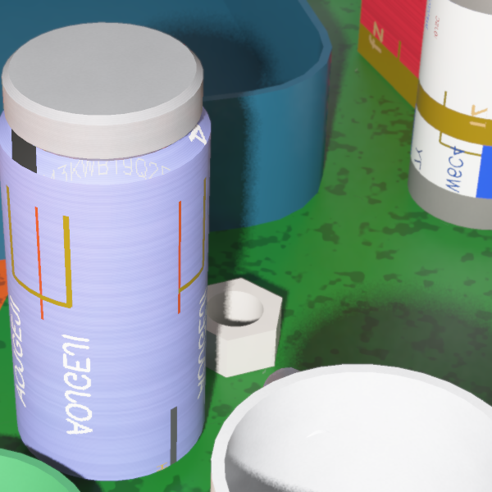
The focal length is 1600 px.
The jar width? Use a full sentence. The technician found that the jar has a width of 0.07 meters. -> For the jar, the width is 0.07 meters.
